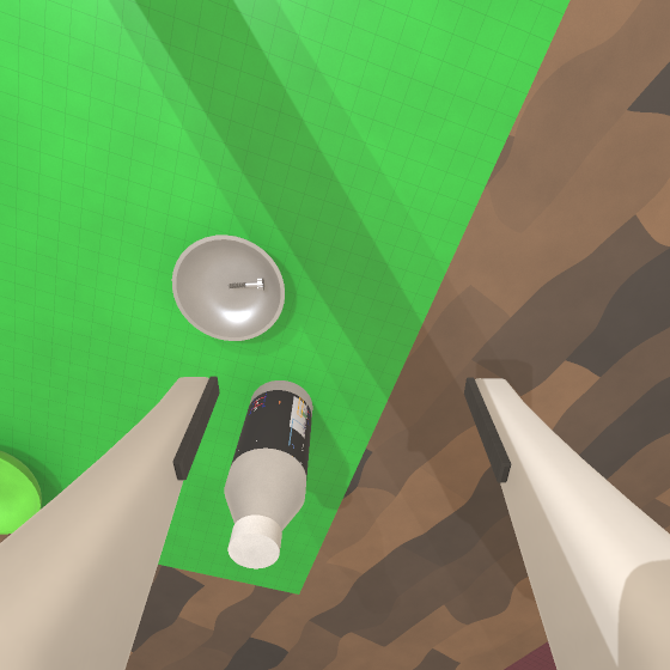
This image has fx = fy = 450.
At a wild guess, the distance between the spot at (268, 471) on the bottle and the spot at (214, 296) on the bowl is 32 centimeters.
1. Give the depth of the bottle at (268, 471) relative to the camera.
~28.7 centimeters
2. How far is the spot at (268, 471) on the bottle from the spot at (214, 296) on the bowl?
~13.8 centimeters
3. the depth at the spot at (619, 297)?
~34.6 centimeters
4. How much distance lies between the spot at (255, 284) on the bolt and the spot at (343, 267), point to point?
~6.6 centimeters
